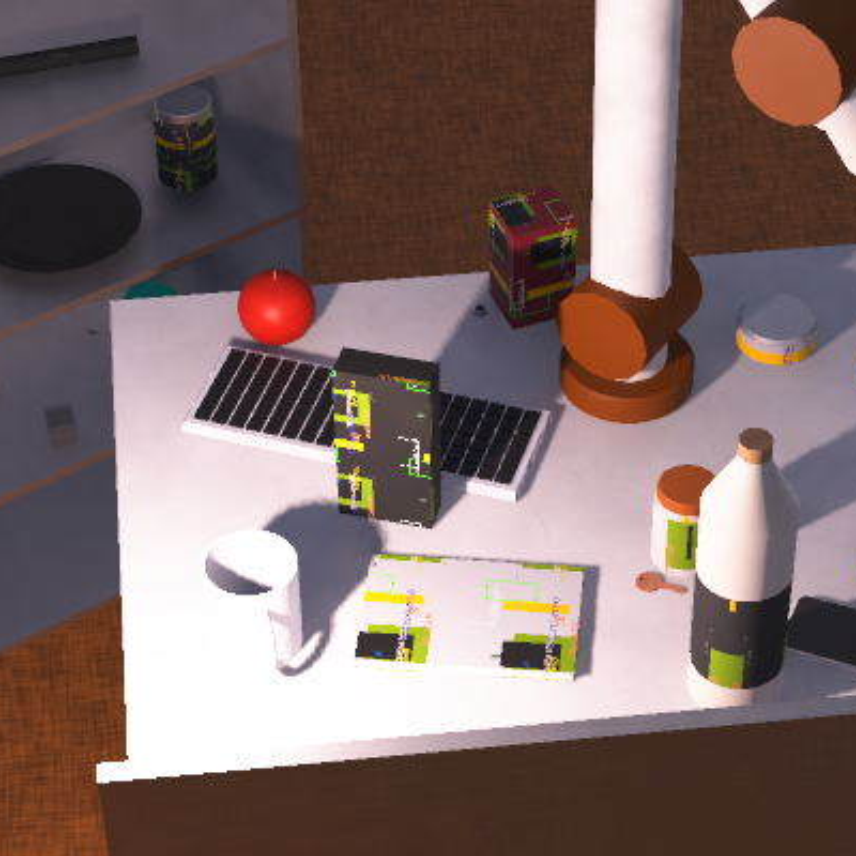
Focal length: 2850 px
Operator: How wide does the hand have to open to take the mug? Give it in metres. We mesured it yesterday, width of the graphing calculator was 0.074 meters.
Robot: About 0.08 meters.
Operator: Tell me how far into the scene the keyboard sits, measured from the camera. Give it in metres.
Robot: 2.92 meters from the camera.
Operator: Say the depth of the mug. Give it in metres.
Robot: It's roughly 2.62 meters from the lens.
